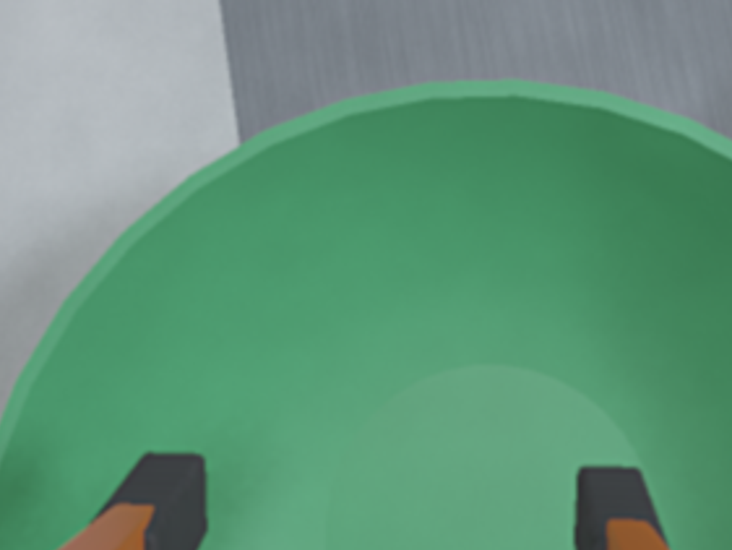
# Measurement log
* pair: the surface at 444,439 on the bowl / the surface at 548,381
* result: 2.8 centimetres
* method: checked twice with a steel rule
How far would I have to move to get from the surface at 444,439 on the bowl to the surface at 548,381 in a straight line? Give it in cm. I get 2.8 centimetres.
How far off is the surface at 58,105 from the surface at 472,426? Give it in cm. It comes to 13.3 centimetres.
